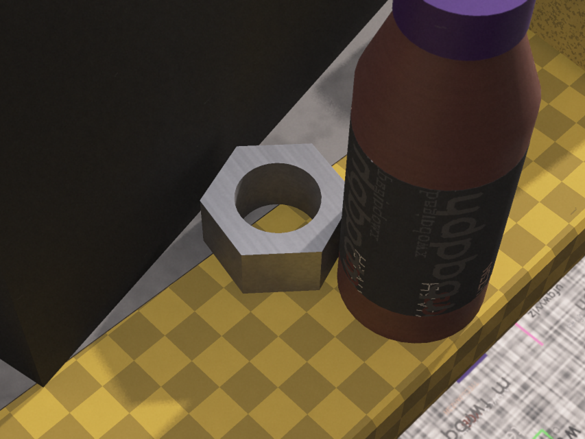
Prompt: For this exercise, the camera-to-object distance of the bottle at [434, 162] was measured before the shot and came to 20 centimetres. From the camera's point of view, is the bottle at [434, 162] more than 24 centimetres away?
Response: No.

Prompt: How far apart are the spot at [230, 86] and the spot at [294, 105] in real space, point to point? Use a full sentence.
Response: The segment joining the spot at [230, 86] and the spot at [294, 105] has a length of 4.1 centimetres.

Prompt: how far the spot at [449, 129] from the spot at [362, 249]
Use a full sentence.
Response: The Euclidean distance from the spot at [449, 129] to the spot at [362, 249] measures 4.5 centimetres.

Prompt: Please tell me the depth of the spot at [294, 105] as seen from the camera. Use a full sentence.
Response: The distance between the lens and the spot at [294, 105] is 29.1 centimetres.

